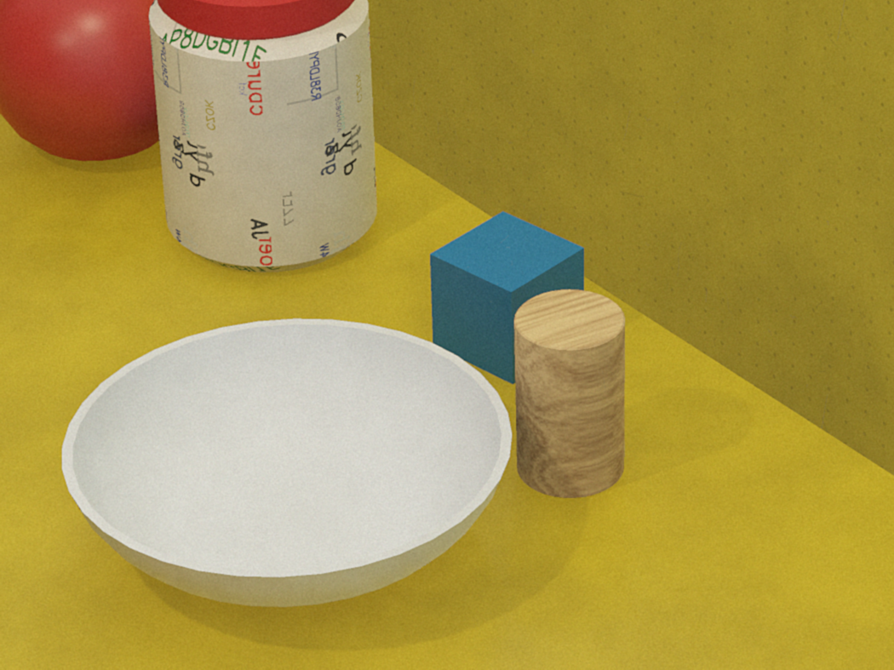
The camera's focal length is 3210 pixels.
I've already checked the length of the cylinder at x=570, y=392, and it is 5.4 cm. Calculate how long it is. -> 5.4 cm
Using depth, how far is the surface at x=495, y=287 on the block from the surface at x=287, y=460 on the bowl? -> Approximately 7.4 cm
